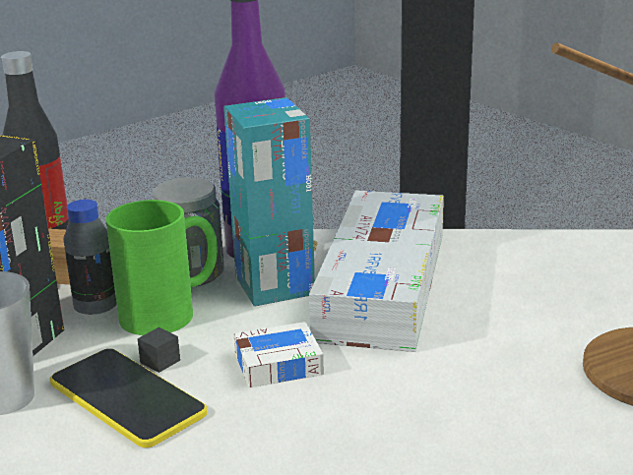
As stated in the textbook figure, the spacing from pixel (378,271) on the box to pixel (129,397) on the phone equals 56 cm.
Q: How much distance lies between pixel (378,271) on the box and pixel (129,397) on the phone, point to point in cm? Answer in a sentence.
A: I get 56 centimetres.
